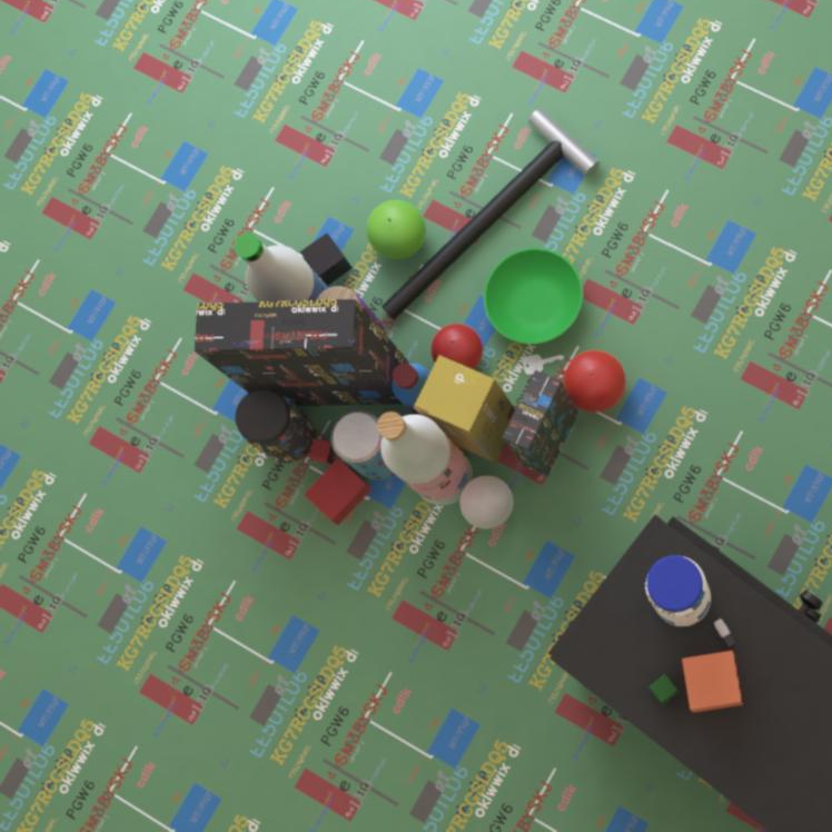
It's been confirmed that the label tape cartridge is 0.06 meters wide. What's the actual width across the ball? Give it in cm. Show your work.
Depth ≈ 214.0 cm
Edge pixels: (461, 502), (512, 502)
Apparent span = 512 - 461 = 51 px
Focal length ≈ 1720 px
Physical span = depth · apparent span / focal length = 214.0 · 51 / 1720 = 6.3 cm
